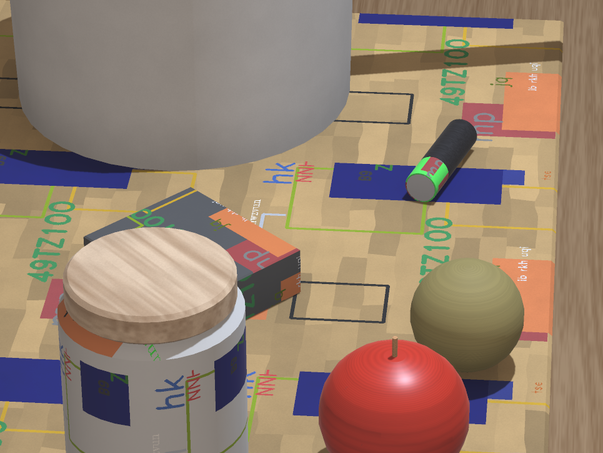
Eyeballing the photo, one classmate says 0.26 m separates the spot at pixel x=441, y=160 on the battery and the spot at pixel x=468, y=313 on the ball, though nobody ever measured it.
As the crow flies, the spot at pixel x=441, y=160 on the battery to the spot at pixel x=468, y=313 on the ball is 0.2 m.
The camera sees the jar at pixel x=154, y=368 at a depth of 1.27 m.
